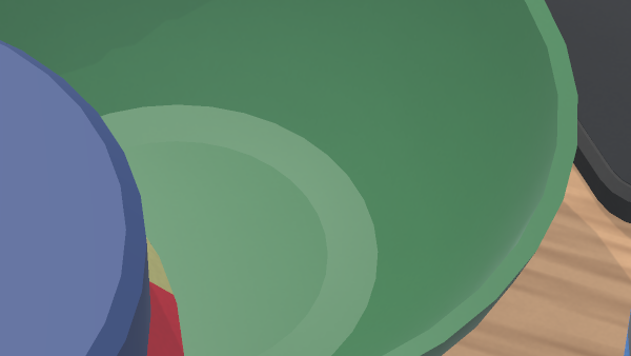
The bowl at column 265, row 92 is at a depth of 441 millimetres.
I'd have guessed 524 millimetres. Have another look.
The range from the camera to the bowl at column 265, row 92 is 441 millimetres.
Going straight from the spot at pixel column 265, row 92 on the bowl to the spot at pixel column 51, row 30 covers 38 millimetres.
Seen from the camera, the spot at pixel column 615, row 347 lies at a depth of 413 millimetres.
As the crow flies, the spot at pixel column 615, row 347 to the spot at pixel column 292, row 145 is 65 millimetres.
